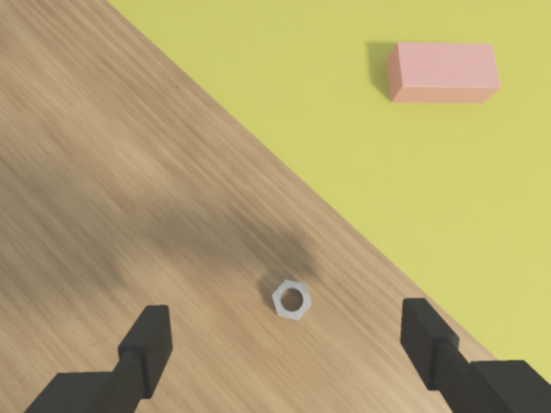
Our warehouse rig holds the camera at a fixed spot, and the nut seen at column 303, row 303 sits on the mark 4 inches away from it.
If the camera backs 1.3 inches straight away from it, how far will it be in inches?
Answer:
5.3 inches
